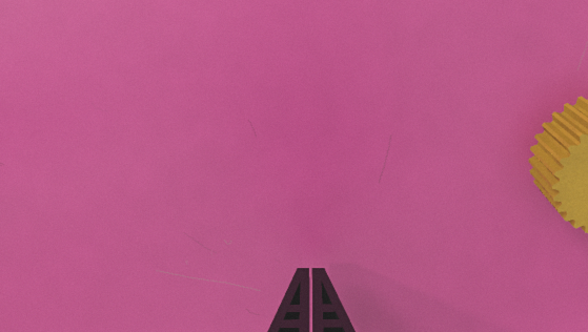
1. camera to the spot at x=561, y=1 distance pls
12 centimetres.
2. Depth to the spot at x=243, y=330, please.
17 centimetres.
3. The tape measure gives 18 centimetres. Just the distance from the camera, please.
18 centimetres.
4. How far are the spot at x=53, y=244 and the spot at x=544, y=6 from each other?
17 centimetres.
